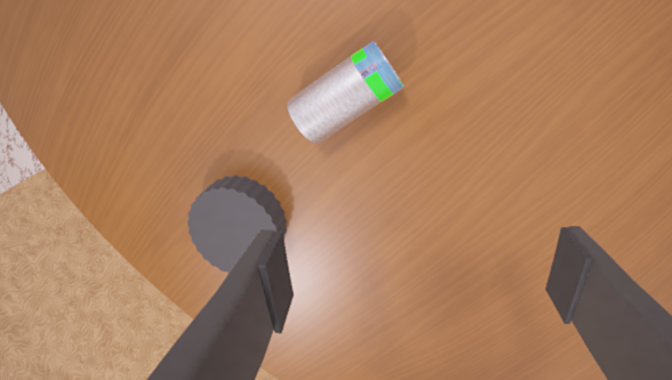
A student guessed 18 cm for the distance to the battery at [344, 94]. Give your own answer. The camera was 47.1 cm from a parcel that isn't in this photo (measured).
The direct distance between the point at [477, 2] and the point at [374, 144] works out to 9.1 cm.
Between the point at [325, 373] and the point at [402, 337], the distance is 7.7 cm.
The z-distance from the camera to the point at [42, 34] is 18.5 cm.
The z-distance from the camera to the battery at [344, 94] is 15.3 cm.
